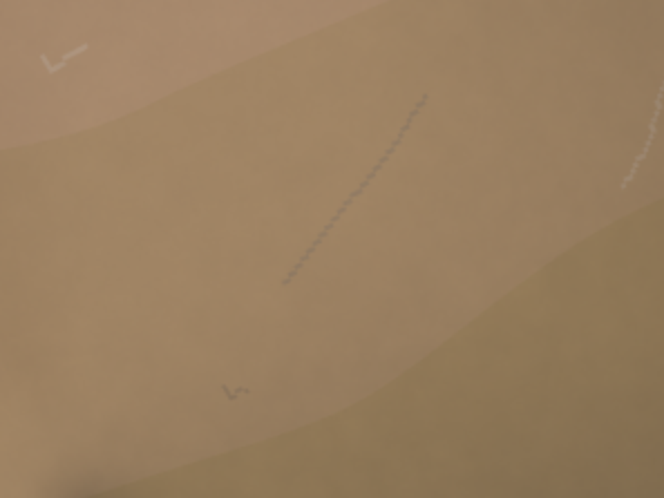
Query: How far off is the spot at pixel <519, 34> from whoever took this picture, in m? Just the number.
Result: 0.11
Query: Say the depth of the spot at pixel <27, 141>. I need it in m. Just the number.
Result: 0.12
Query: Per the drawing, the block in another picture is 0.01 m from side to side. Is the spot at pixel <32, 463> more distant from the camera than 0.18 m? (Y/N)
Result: N
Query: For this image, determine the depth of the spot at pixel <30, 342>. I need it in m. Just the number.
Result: 0.13
